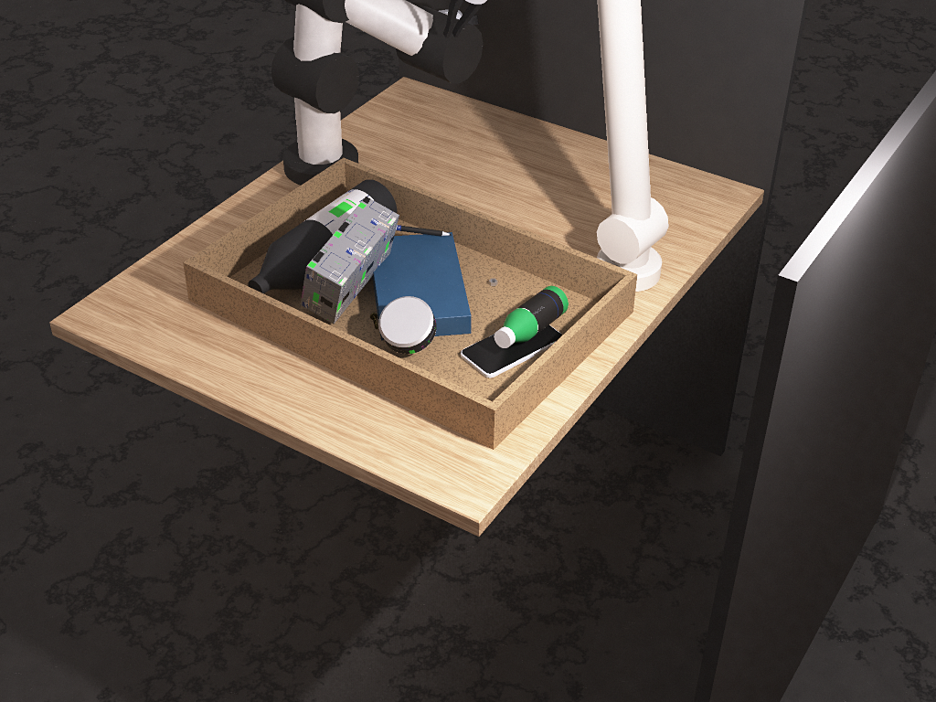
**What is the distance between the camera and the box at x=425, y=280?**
About 213 cm.

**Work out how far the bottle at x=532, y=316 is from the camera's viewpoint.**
About 202 cm.

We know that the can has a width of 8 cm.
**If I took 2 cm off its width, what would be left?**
6 cm.

